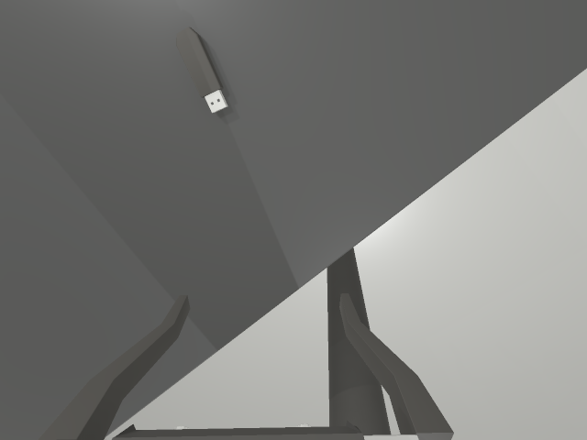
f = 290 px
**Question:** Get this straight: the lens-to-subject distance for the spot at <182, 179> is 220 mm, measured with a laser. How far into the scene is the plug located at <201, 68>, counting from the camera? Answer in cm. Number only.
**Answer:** 18.3

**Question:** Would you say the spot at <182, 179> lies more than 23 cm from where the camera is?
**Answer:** no

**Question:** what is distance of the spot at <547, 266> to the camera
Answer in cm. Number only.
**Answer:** 112.5

